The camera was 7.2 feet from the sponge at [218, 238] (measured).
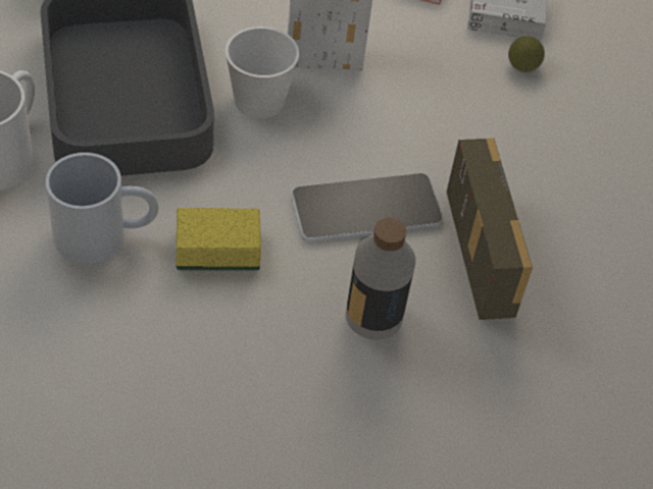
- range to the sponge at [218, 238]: 7.2 feet
